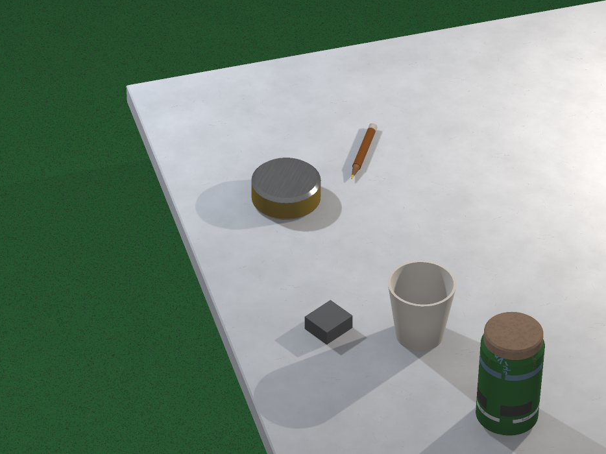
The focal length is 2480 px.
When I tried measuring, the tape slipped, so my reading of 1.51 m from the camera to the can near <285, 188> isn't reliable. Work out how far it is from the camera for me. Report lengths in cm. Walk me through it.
True size: about 8.4 cm
Edge pixels: (251, 188), (320, 188)
Size in the image = 320 - 251 = 69 px
Distance = focal length * true size / size in the image = 2480 * 8.4 / 69 = 301.9 cm
